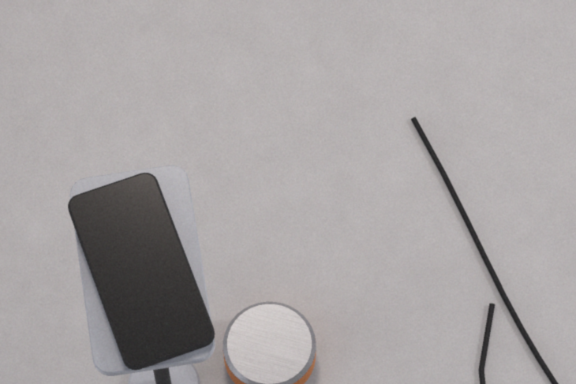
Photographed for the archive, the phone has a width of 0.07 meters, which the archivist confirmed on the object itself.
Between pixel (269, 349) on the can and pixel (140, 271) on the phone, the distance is 0.28 meters.
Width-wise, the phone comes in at 0.07 meters.
